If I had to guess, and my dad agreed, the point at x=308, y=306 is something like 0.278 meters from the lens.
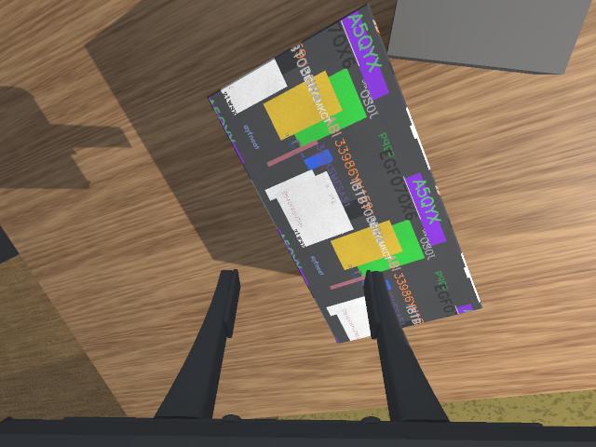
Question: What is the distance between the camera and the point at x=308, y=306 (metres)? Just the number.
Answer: 0.289

